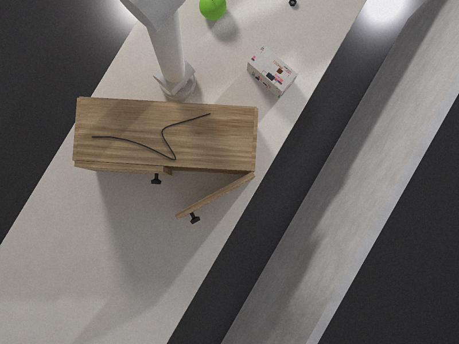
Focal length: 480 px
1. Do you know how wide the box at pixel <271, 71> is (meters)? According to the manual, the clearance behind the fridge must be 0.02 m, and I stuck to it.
Close to 0.09 m.
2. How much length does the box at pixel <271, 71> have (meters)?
0.12 m.
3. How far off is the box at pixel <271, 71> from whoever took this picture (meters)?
1.27 m, roughly.
